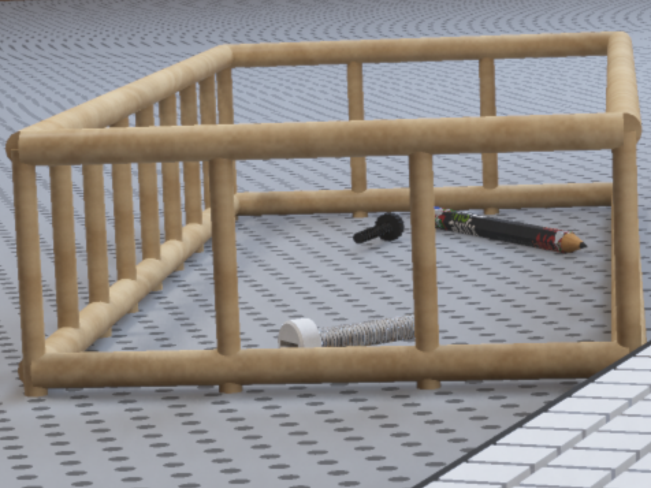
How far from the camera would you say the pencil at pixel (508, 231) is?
The pencil at pixel (508, 231) is at a depth of 105.7 cm.
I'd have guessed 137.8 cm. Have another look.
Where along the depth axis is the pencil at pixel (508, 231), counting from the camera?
The range from the camera to the pencil at pixel (508, 231) is 105.7 cm.
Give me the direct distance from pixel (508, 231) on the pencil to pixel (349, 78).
The Euclidean distance from pixel (508, 231) on the pencil to pixel (349, 78) measures 13.7 cm.
